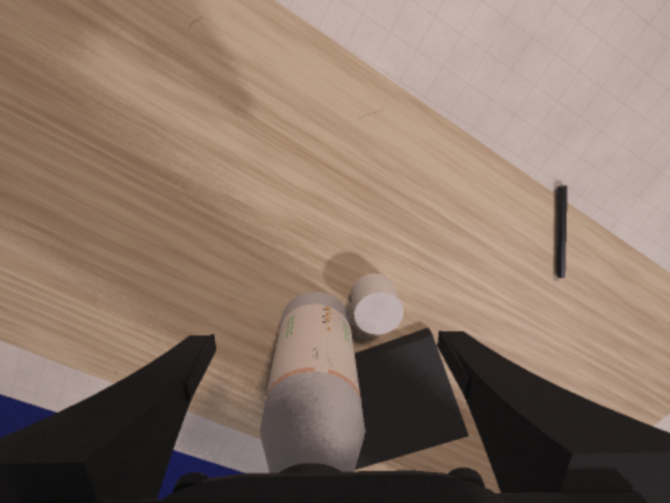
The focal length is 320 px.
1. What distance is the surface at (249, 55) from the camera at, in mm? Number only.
155
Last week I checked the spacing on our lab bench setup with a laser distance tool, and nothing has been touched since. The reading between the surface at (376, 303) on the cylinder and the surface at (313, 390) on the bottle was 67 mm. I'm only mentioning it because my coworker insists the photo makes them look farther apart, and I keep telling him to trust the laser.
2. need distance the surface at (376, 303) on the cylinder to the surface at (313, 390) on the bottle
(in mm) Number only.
67
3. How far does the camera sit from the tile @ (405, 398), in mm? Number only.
231
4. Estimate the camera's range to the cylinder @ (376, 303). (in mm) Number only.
183
